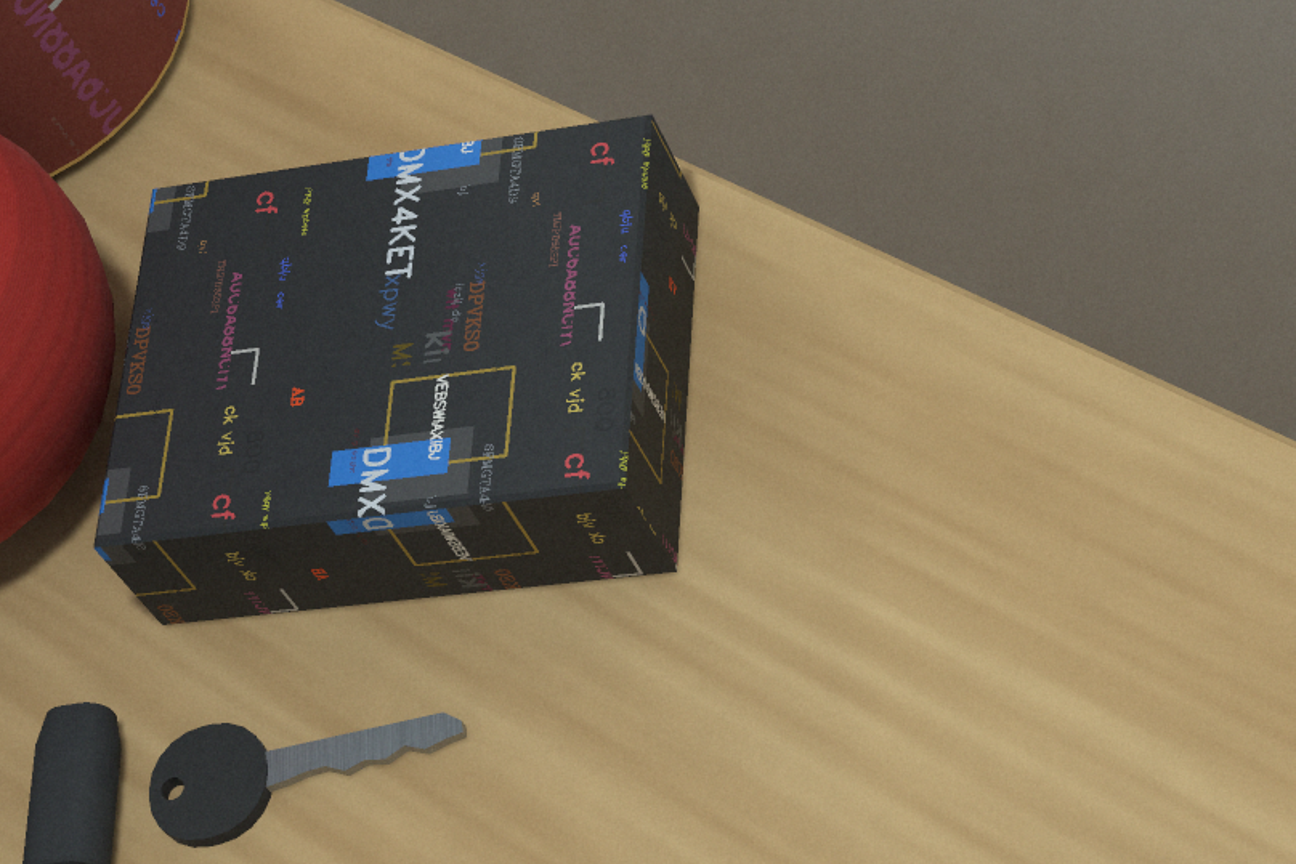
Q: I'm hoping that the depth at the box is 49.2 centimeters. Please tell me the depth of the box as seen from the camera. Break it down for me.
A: Actual size ≈ 9.4 cm
Opposite edges: (117, 399), (689, 340)
Size in the image = √((689 - 117)² + (399 - 340)²) = 575 px
Focal length ≈ 3360 px
Distance = focal length × actual size / size in the image = 3360 × 9.4 / 575 = 54.9 cm
